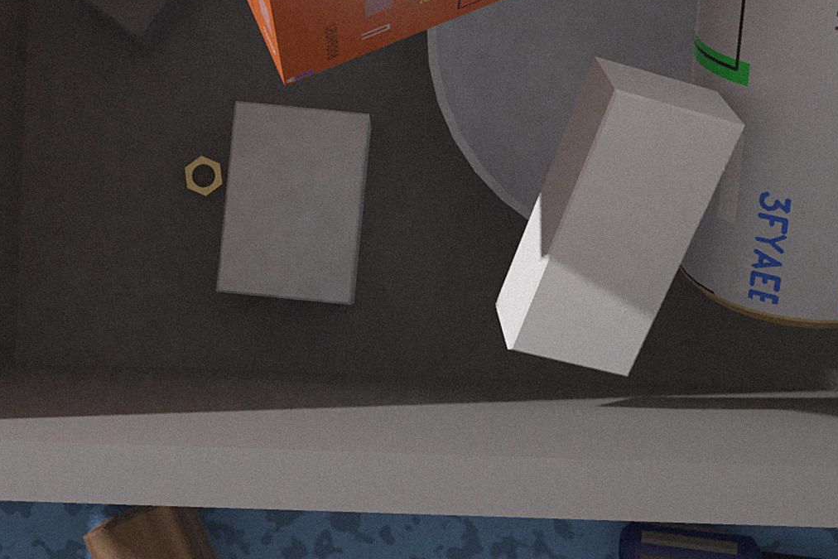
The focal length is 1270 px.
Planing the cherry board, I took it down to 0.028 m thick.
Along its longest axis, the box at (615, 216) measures 0.083 m.
